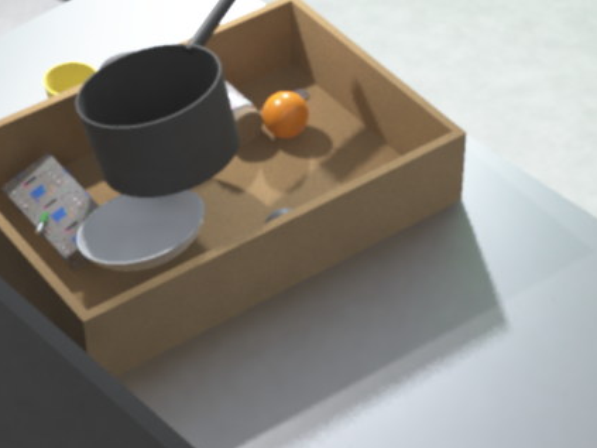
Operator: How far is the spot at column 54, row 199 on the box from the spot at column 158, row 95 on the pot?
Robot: The Euclidean distance from the spot at column 54, row 199 on the box to the spot at column 158, row 95 on the pot measures 0.21 m.
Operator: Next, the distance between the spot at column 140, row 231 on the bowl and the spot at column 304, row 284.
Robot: The direct distance between the spot at column 140, row 231 on the bowl and the spot at column 304, row 284 works out to 0.23 m.
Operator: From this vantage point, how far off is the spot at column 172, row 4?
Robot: Relative to the camera, the spot at column 172, row 4 sits at a depth of 2.87 m.
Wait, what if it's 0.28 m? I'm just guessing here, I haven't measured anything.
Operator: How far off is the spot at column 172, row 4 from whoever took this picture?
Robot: The distance from the camera to the spot at column 172, row 4 is 2.87 m.
